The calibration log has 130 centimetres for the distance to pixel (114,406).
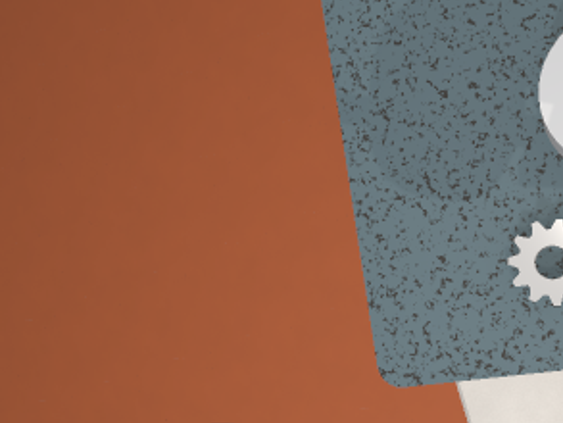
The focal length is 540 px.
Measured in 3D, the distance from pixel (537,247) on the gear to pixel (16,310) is 148 centimetres.
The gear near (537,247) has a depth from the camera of 22 centimetres.
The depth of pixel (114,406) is 130 centimetres.
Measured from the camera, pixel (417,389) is 95 centimetres away.
